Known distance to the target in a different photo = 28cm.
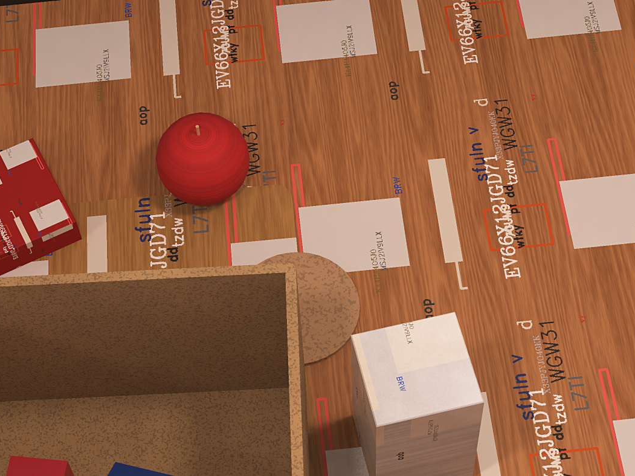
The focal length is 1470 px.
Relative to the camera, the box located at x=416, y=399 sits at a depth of 92.6cm.
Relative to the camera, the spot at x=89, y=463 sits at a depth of 104.1cm.
